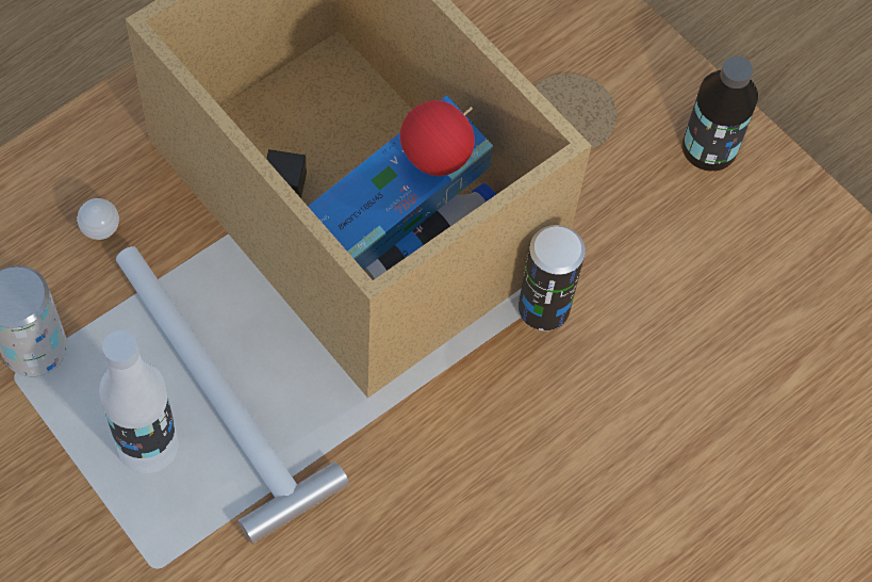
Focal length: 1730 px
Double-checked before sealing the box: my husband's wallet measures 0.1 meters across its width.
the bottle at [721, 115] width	0.06 meters.
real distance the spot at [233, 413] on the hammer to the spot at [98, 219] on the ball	0.25 meters.
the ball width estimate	0.04 meters.
